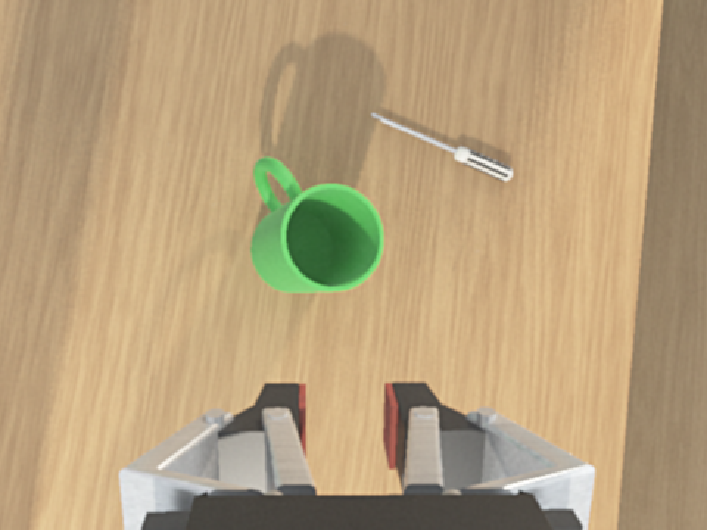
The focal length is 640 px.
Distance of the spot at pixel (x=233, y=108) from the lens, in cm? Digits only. 50.7
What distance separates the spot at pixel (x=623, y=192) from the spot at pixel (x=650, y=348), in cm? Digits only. 27
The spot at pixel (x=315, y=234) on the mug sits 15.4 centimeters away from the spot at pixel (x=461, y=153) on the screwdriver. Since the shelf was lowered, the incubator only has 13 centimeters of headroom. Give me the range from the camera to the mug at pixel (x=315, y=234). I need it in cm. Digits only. 54
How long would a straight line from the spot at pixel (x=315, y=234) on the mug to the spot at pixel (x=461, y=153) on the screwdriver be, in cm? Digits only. 15.4
